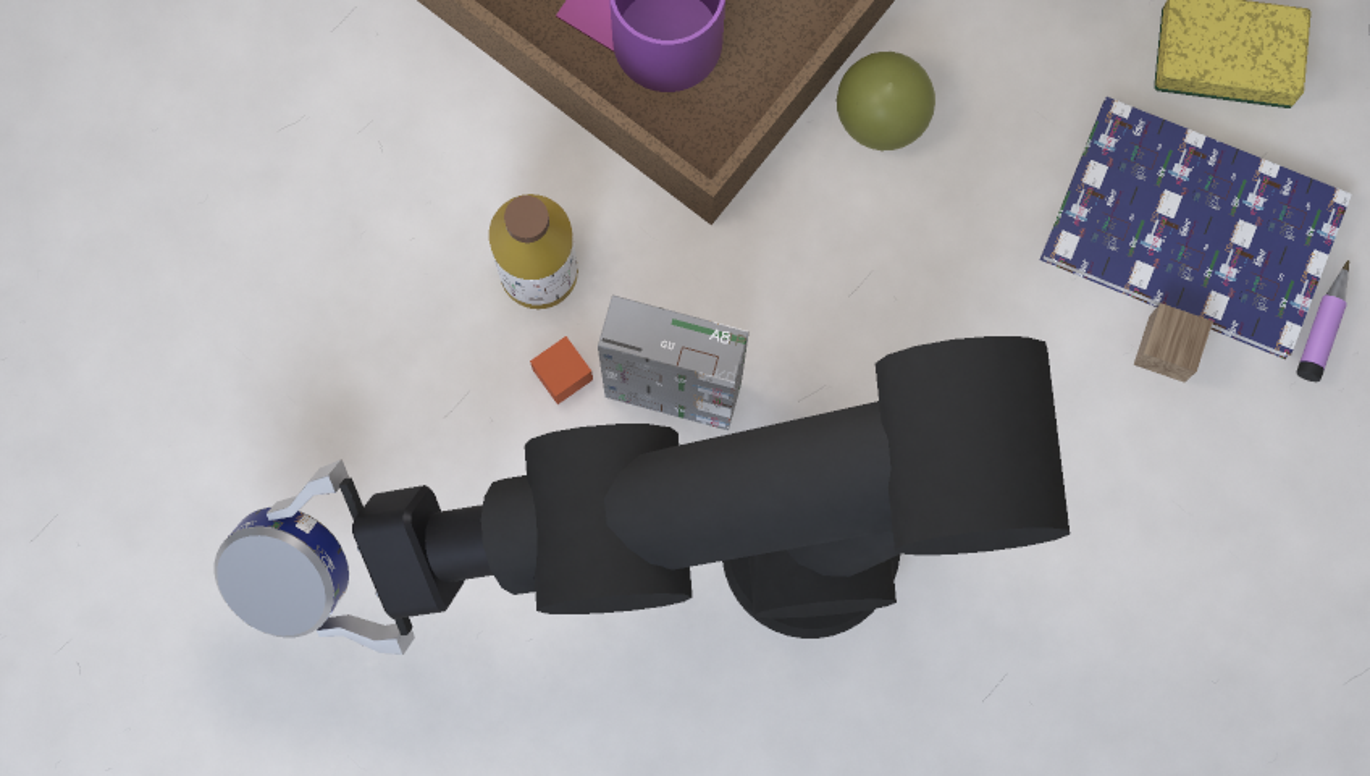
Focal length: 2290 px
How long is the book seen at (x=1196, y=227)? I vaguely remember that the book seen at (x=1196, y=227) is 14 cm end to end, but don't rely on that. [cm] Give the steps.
Depth ≈ 169.7 cm
Endpoints: (1073, 179), (1319, 277)
Apparent size = √((1319 - 1073)² + (277 - 179)²) = 265 px
Actual size = depth × apparent size / focal length = 169.7 × 265 / 2290 = 19.6 cm
